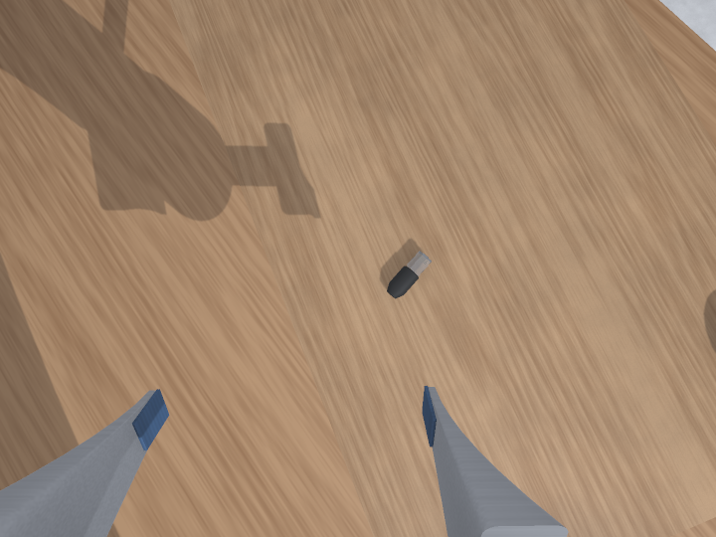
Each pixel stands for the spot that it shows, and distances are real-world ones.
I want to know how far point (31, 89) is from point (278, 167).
approximately 0.233 m
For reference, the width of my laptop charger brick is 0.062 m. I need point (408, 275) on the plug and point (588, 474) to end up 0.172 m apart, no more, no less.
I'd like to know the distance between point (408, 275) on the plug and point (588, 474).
approximately 0.18 m
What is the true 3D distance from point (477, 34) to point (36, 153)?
approximately 0.381 m
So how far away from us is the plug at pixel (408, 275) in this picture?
approximately 0.23 m
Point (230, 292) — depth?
approximately 0.247 m
